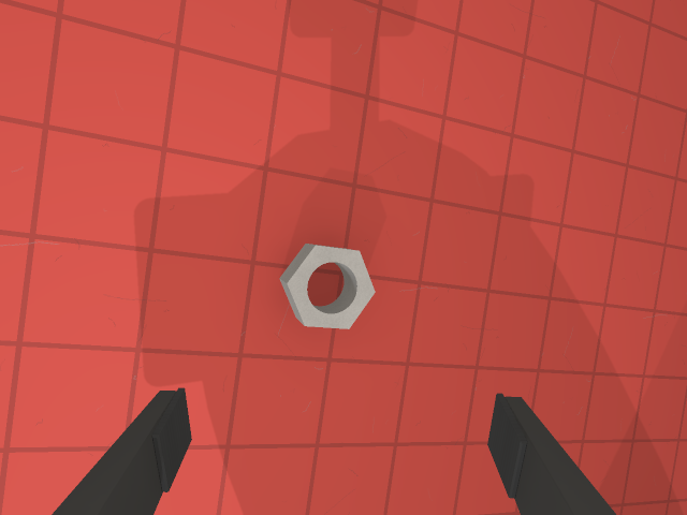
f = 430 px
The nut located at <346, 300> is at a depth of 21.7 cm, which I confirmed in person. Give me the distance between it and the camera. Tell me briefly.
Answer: Depth: 21.7 cm.
